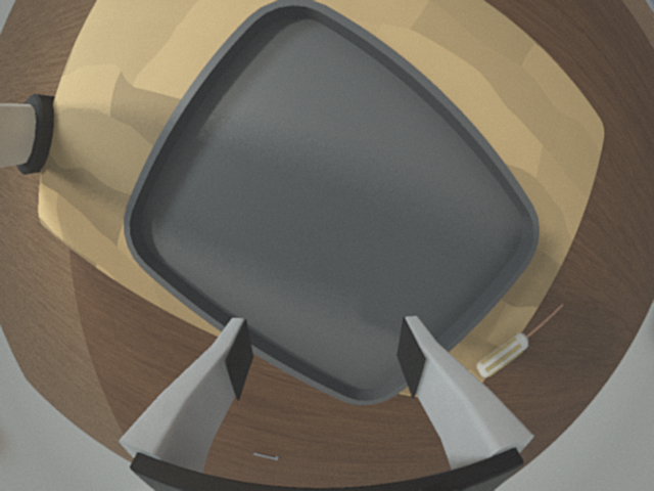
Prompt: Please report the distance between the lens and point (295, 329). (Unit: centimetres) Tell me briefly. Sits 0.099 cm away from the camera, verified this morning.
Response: It looks closer to 18.4 cm, so I'd double-check that 0.099 cm.

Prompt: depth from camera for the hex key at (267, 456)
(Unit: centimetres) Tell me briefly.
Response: Estimated at 25.5 cm.

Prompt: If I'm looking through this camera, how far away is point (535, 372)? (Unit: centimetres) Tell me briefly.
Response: I'd say 22.1 cm.

